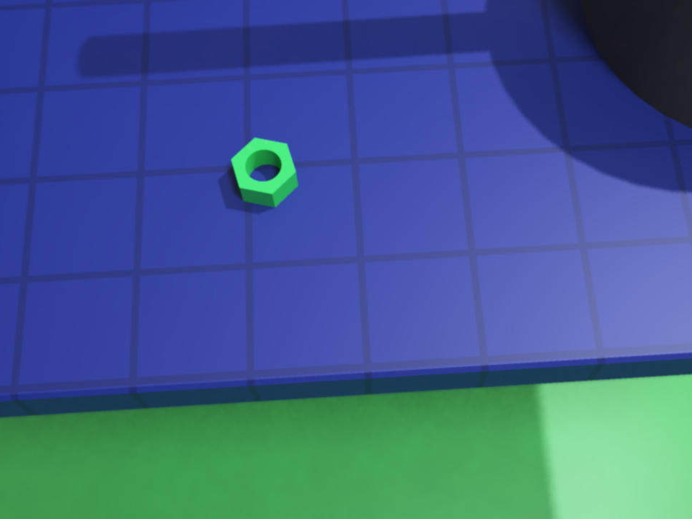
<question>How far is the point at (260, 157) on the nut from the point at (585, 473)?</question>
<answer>A straight line from the point at (260, 157) on the nut to the point at (585, 473) would be 76.8 cm long.</answer>
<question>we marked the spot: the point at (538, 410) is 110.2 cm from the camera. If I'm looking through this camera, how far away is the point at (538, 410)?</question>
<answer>The point at (538, 410) sits 110.2 cm from the camera.</answer>
